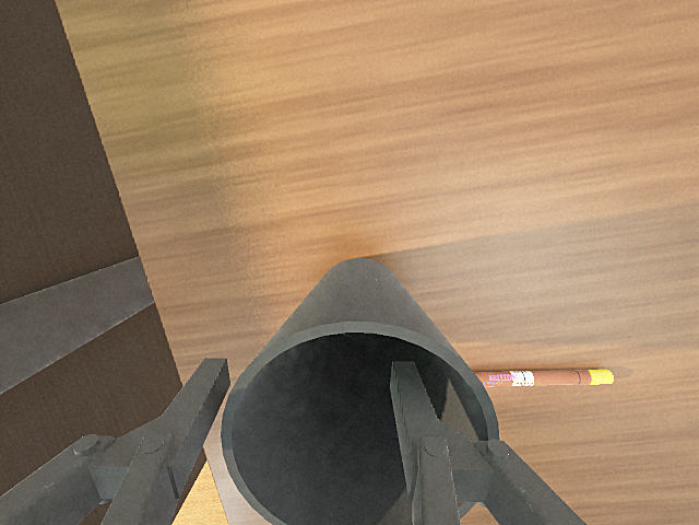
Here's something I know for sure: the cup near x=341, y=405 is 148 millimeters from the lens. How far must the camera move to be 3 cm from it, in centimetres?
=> 11.8 cm
